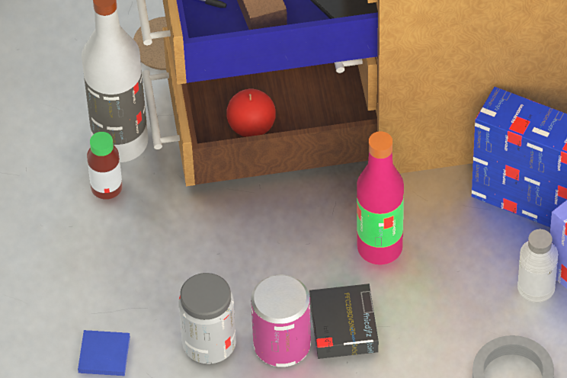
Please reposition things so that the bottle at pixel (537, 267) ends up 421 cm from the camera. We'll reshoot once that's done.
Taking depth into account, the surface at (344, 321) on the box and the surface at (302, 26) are 39 cm apart.
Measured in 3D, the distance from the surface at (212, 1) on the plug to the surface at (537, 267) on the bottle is 54 cm.
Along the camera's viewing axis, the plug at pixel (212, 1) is 391 cm out.
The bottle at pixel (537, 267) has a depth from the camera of 385 cm.
